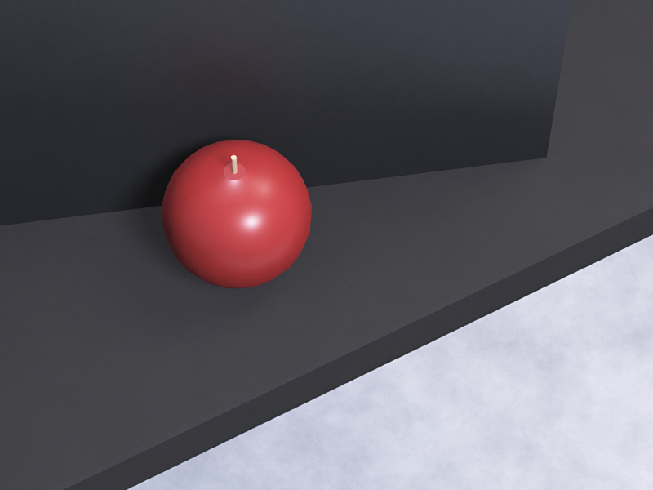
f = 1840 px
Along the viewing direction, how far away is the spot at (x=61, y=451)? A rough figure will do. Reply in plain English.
The spot at (x=61, y=451) is at a depth of 81 cm.
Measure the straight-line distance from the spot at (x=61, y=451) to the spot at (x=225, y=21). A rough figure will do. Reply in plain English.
A straight line from the spot at (x=61, y=451) to the spot at (x=225, y=21) would be 20 cm long.
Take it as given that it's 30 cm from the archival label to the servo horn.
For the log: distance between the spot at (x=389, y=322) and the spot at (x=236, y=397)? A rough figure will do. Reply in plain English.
Between the spot at (x=389, y=322) and the spot at (x=236, y=397), the distance is 8 cm.
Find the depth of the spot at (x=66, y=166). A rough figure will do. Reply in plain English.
The camera sees the spot at (x=66, y=166) at a depth of 86 cm.
